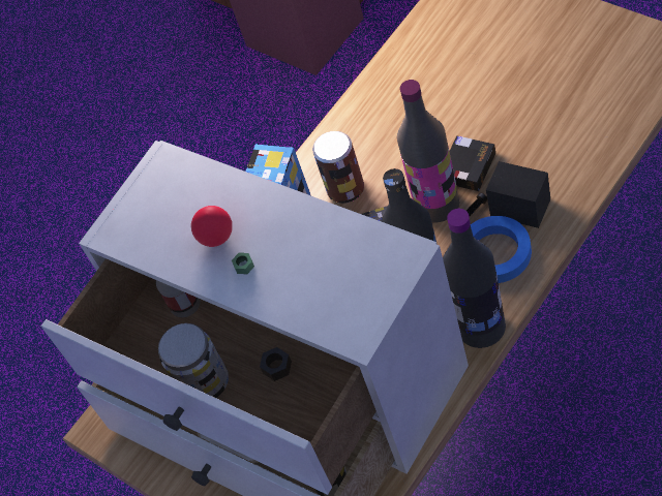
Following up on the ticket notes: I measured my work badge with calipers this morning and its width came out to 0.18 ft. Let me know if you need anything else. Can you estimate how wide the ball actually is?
About 0.2 ft across.
